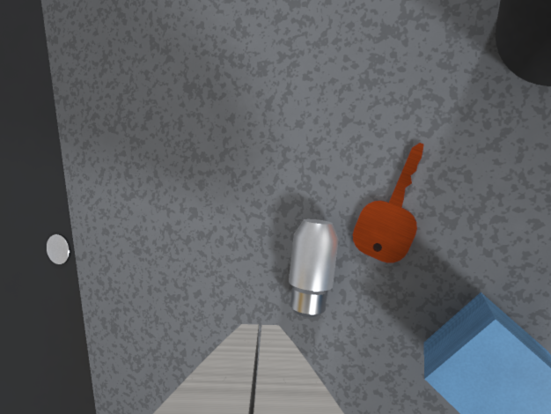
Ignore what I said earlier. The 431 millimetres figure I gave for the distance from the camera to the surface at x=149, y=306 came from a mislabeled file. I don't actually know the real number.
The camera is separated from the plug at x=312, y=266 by 163 millimetres.
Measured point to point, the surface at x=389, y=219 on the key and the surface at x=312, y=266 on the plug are 40 millimetres apart.
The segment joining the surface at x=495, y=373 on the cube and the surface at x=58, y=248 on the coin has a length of 245 millimetres.
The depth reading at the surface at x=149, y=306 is 222 millimetres.
